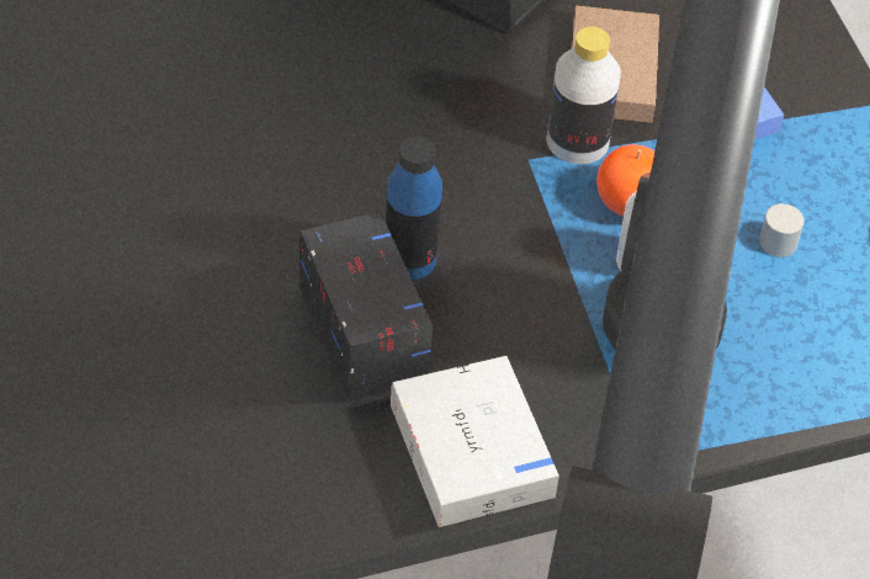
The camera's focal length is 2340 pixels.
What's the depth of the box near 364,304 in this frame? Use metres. 1.92 m.
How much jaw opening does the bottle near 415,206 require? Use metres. 0.05 m.
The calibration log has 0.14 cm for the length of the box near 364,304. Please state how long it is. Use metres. I think there's been a mix-up: it looks like 0.14 m, not 0.14 cm.
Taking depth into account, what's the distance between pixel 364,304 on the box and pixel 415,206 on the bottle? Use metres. 0.1 m.
